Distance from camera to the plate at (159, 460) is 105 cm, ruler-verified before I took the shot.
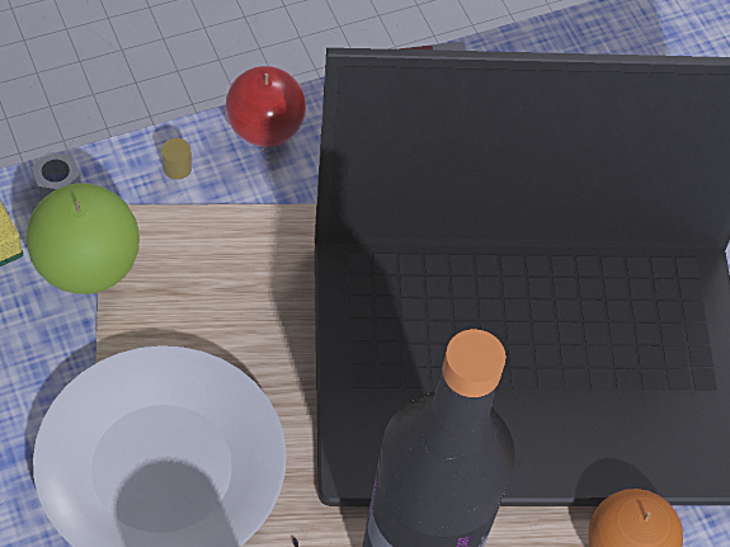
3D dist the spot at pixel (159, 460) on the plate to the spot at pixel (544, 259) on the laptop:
32 cm
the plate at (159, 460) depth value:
105 cm
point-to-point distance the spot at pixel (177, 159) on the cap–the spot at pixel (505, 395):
31 cm
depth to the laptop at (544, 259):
115 cm
